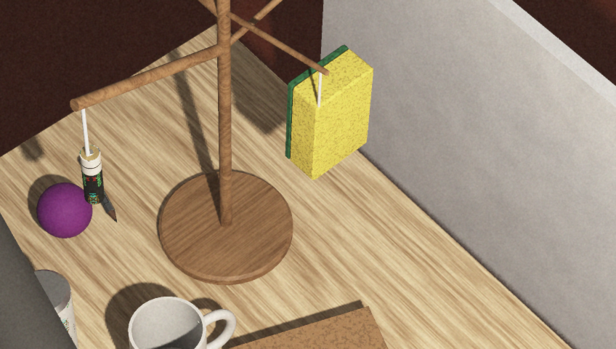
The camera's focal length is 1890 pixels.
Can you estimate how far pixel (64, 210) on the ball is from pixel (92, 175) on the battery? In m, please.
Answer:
0.23 meters
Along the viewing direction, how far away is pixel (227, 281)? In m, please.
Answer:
1.89 meters
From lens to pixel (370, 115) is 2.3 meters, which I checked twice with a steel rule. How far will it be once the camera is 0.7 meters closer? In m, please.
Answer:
1.6 meters
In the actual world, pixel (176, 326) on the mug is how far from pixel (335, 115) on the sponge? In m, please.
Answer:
0.29 meters
